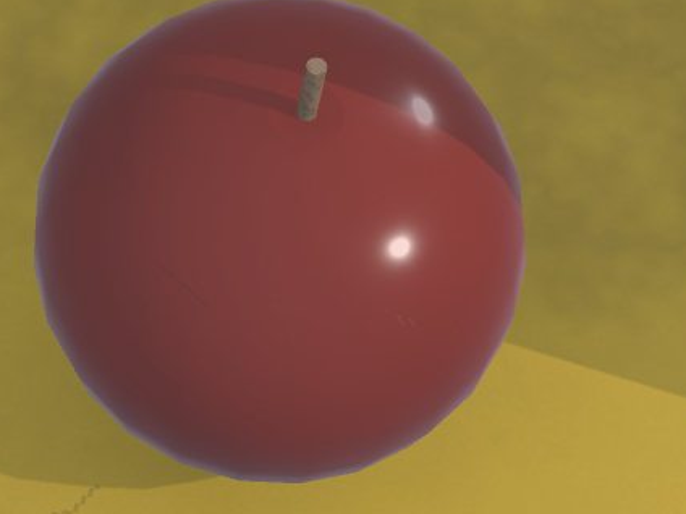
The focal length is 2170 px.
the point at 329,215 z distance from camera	26.3 centimetres
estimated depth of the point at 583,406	32.3 centimetres
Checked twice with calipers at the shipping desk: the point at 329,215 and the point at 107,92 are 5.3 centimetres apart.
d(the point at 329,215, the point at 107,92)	5.3 centimetres
